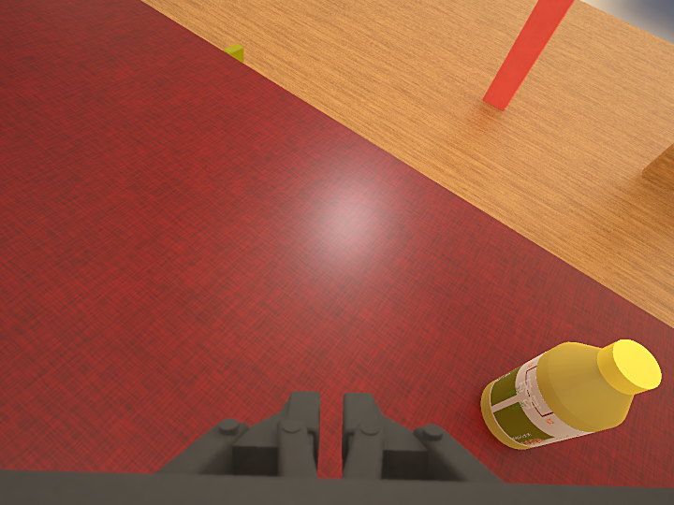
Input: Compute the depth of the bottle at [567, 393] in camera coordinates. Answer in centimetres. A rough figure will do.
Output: 25 cm, roughly.
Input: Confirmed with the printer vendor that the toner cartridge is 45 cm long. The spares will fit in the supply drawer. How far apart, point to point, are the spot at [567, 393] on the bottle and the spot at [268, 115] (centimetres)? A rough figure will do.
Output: Around 43 cm, point to point.
